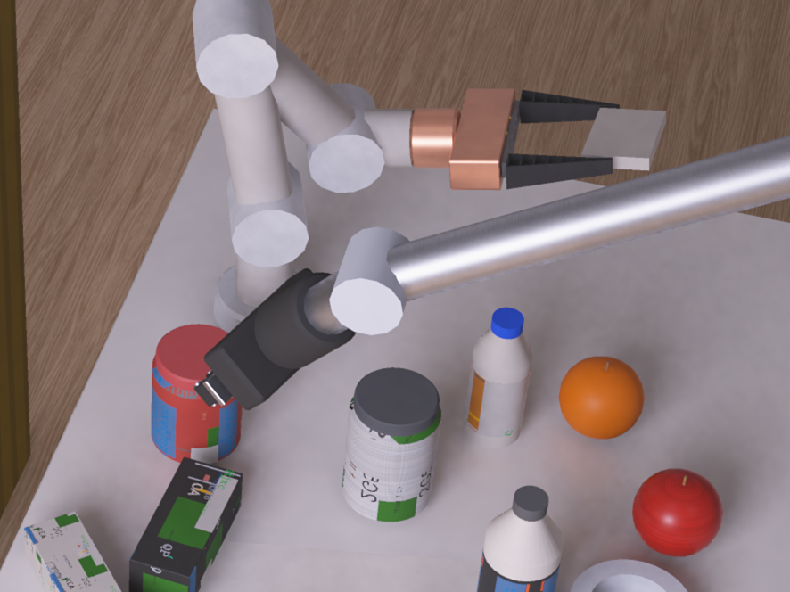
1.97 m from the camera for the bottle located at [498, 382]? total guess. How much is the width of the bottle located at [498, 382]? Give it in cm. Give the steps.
Distance: about 233.1 cm
Endpoints: (470, 373), (527, 382)
Size in the image = sqrt((527 - 470)^2 + (382 - 373)^2) = 58 px
Focal length: about 2470 px
Actual size = distance * size in the image / focal length = 233.1 * 58 / 2470 = 5.5 cm
